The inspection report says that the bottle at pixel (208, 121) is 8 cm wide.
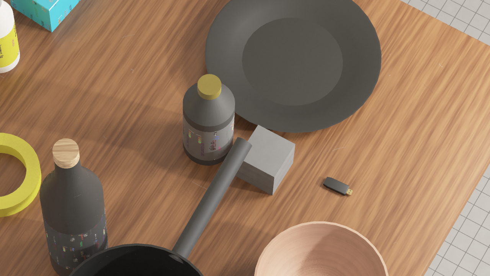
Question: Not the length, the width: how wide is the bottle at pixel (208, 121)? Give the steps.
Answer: Actual size = 8.0 cm (as stated)
No estimate is needed, so the answer is 8.0 cm.
